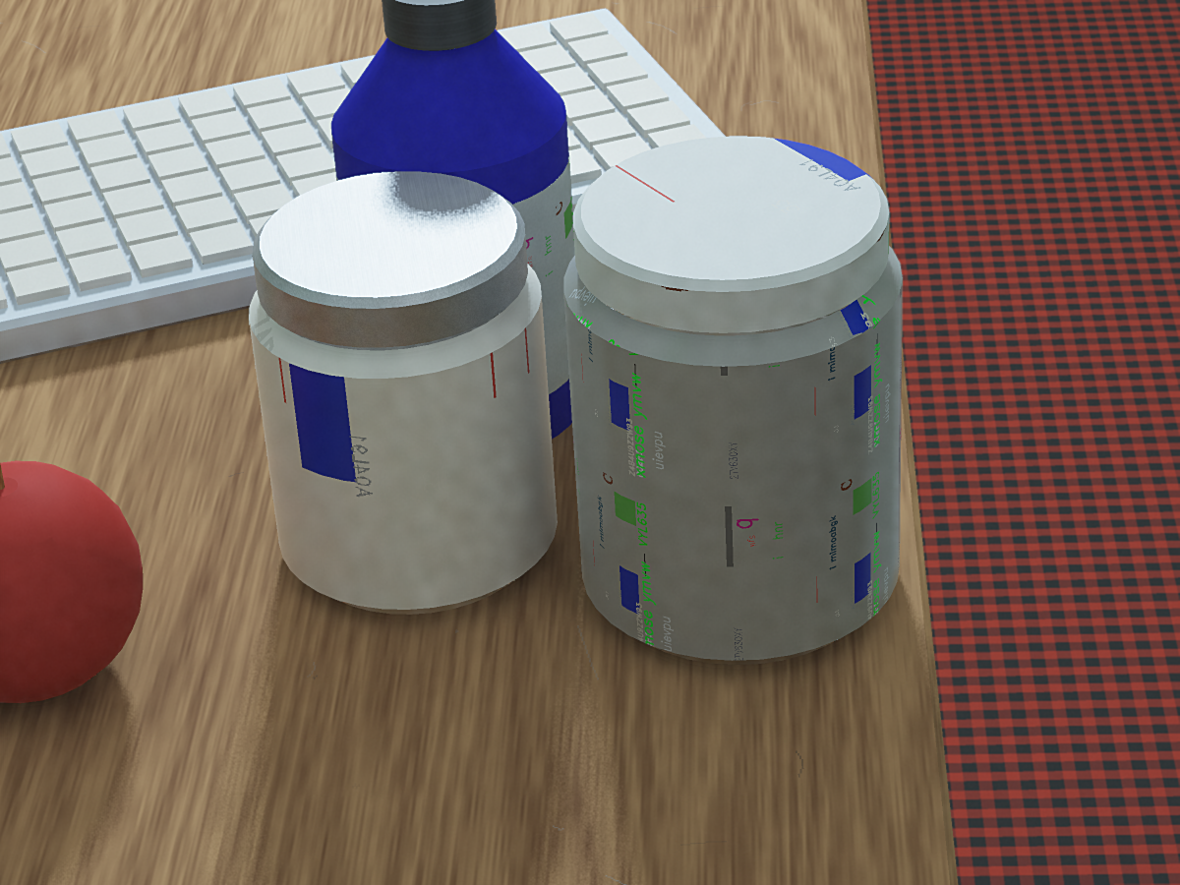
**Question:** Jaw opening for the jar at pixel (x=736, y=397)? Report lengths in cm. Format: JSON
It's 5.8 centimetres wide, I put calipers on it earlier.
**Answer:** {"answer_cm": 5.8}

